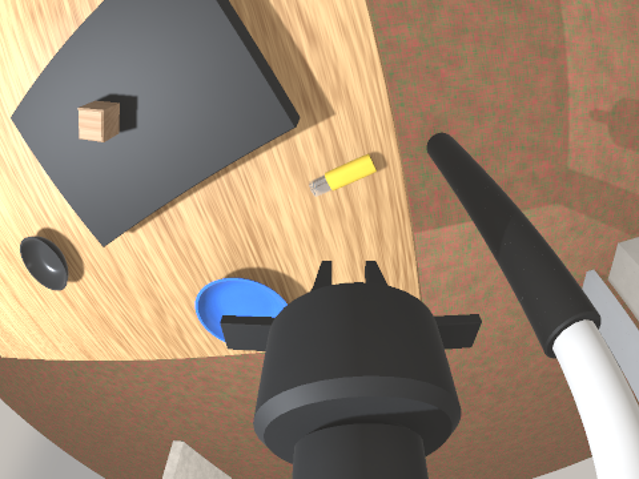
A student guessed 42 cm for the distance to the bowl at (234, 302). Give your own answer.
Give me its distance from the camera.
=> 35.1 cm
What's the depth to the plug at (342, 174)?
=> 26.1 cm
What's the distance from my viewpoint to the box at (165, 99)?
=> 21.3 cm
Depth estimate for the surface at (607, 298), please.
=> 103.4 cm
